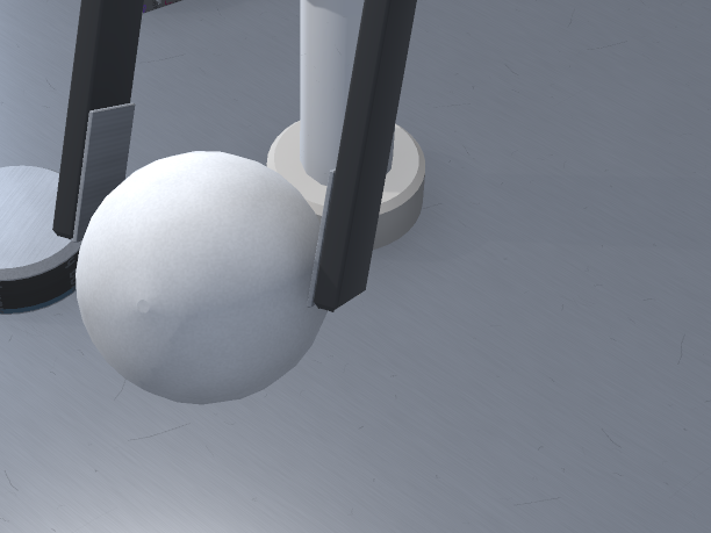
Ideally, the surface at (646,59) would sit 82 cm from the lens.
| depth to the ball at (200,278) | 33.8 cm. |
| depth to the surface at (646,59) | 91 cm. |
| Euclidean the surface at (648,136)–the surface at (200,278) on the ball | 57 cm. |
